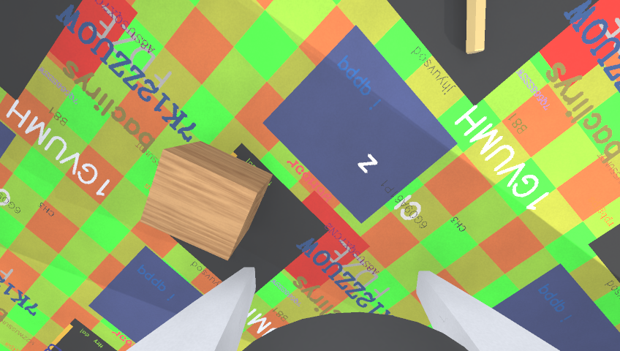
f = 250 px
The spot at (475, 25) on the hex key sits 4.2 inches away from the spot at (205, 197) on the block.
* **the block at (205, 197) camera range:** 3.3 inches
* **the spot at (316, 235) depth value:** 4.4 inches
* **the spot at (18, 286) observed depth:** 5 inches
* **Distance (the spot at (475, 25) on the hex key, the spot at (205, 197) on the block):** 4.2 inches
